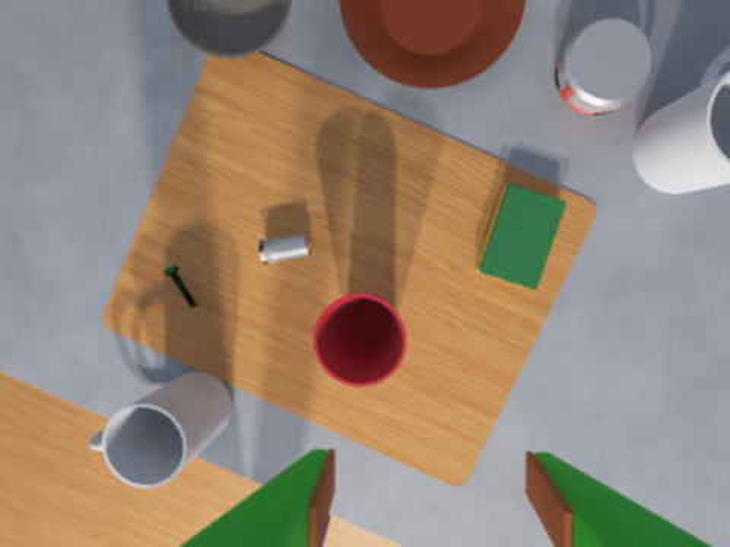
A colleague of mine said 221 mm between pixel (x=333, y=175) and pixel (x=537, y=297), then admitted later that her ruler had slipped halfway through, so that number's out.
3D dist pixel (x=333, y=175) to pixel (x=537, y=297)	257 mm
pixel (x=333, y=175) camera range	441 mm
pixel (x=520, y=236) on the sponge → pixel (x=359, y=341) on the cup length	202 mm
